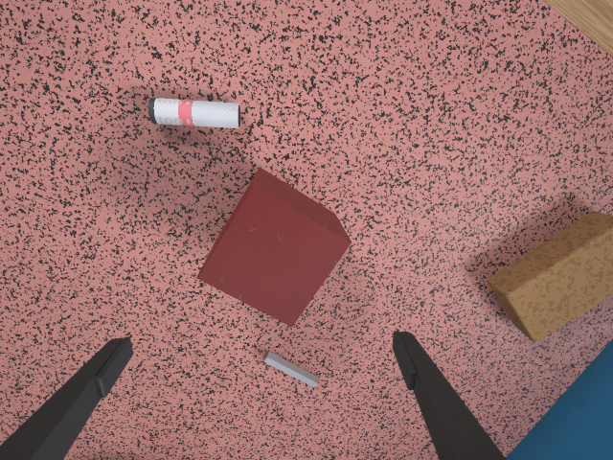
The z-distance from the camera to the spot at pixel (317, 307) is 26 cm.
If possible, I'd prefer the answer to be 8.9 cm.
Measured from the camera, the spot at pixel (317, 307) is 26 cm away.
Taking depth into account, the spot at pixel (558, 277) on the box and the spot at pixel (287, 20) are 23.9 cm apart.
